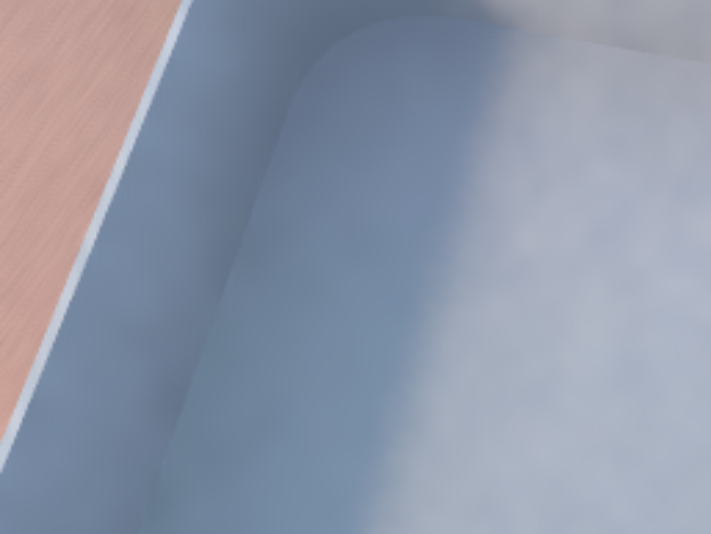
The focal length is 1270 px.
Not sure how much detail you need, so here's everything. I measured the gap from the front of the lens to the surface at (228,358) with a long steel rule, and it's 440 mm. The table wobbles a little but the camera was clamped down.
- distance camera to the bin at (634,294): 423 mm
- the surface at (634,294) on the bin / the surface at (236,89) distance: 148 mm
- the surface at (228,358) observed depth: 440 mm
